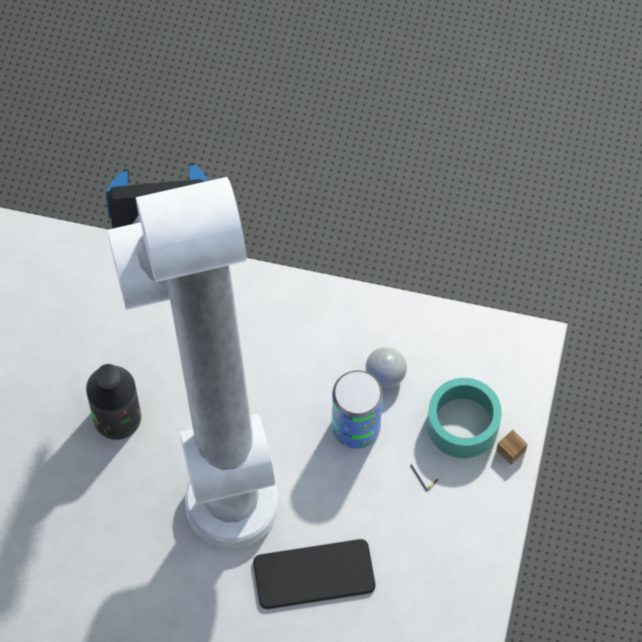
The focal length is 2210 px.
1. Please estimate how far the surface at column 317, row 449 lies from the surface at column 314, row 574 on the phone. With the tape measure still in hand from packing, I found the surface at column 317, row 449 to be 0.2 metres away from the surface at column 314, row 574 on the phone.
0.2 metres
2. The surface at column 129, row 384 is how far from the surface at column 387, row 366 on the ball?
0.4 metres
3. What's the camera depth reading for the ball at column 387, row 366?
3.3 metres
